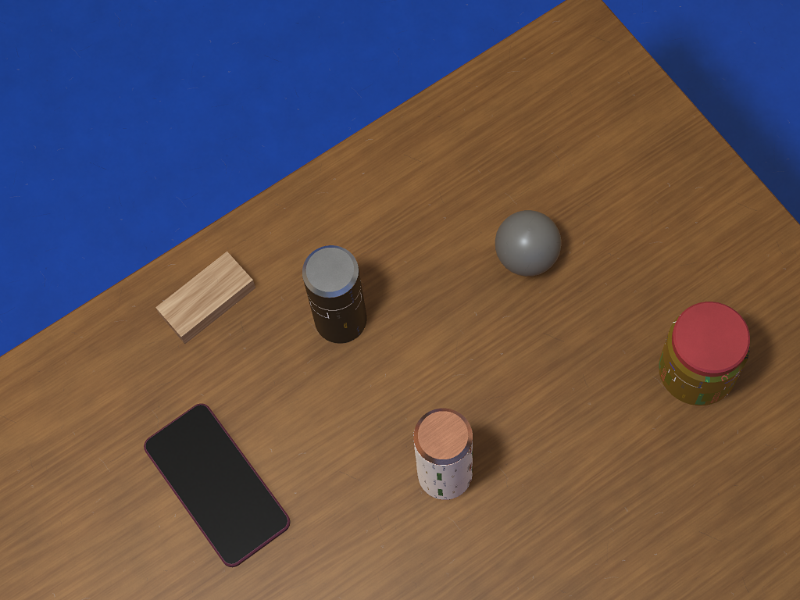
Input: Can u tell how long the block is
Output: 0.09 m
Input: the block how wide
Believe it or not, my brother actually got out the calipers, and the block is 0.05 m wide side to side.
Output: 0.05 m
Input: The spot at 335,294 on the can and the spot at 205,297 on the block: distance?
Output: 0.19 m
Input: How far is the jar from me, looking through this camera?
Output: 1.48 m
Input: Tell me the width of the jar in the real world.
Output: 0.08 m
